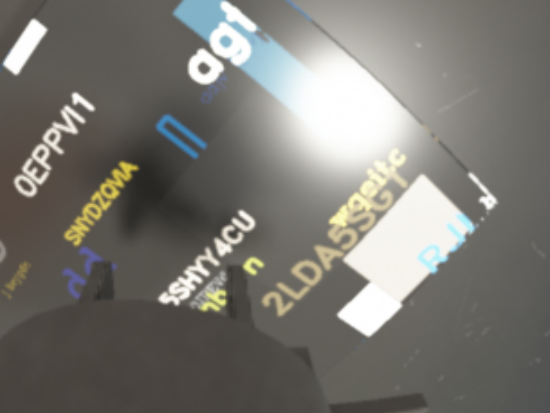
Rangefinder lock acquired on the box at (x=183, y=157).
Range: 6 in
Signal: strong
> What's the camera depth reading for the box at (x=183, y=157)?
6 in
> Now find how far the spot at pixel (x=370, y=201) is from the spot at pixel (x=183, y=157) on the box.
3 in
